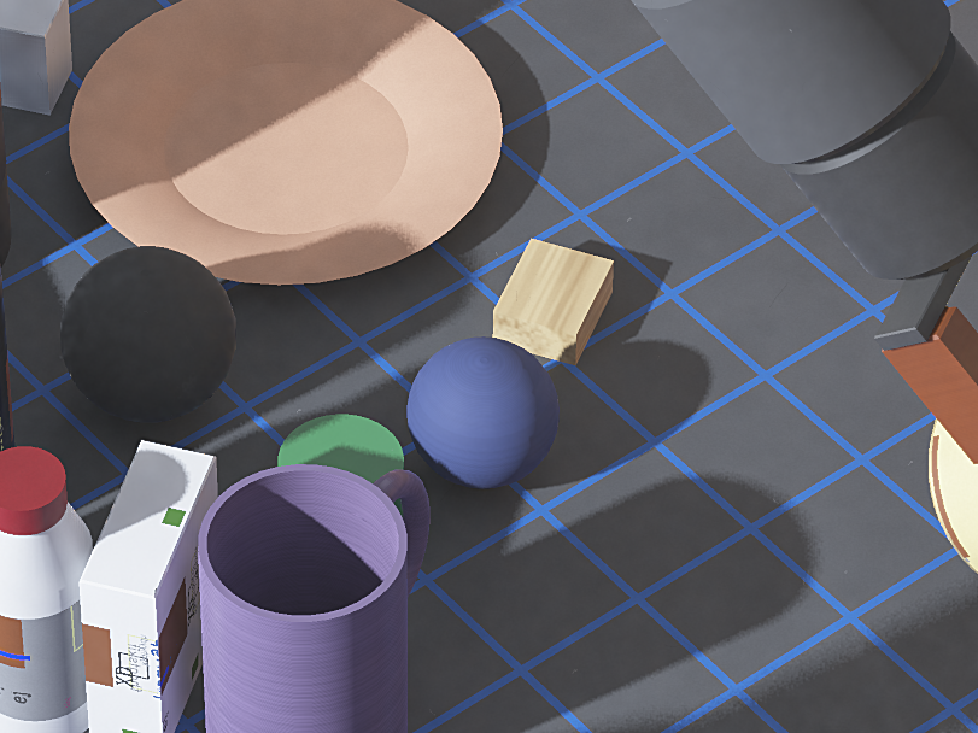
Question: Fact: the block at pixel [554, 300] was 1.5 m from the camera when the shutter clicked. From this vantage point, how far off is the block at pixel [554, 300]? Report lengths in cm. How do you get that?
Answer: Depth ≈ 150.0 cm (from the question)
No estimate is needed, so the answer is 150.0 cm.
